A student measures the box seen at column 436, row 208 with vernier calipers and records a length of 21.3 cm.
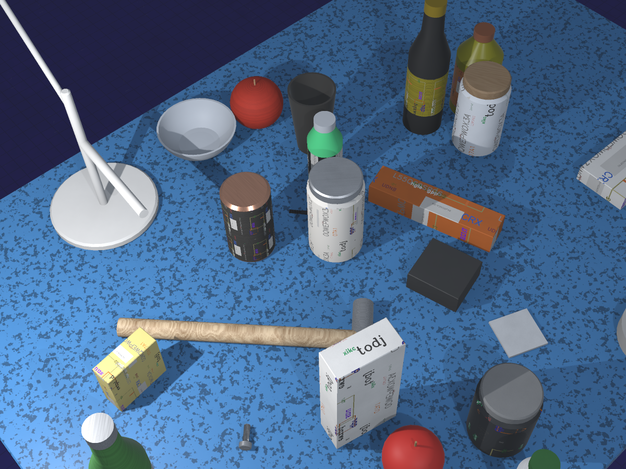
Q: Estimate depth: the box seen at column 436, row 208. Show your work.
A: True size = 21.3 cm (from the question)
Opposite edges: (372, 180), (499, 234)
Apparent size = √((499 − 372)² + (234 − 180)²) = 138 px
Focal length ≈ 850 px
Distance from the camera = focal length × true size / apparent size = 850 × 21.3 / 138 = 131.2 cm
